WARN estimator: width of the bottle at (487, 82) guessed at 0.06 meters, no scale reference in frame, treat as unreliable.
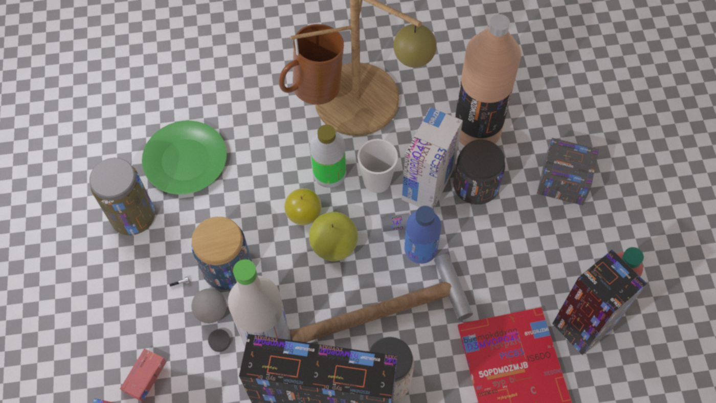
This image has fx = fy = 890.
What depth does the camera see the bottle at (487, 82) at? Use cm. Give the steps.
Physical size ≈ 8.6 cm
Endpoints: (461, 76), (513, 85)
Apparent size = √((513 - 461)² + (85 - 76)²) = 53 px
Distance = focal length · physical size / apparent size = 890 · 8.6 / 53 = 144.4 cm
